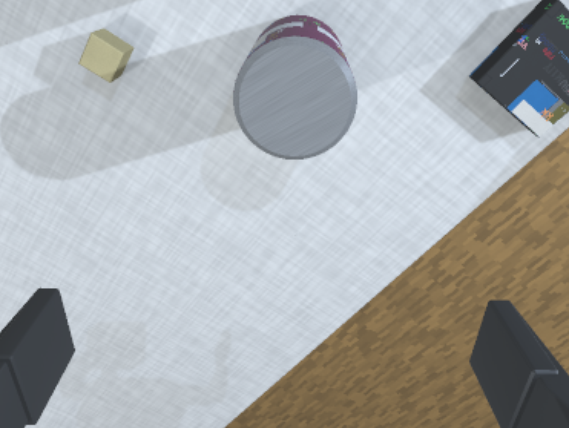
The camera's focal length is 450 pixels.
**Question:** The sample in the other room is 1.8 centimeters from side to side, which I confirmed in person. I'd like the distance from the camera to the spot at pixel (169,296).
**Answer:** 48.8 centimeters

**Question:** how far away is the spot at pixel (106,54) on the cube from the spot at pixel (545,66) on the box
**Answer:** 32.4 centimeters

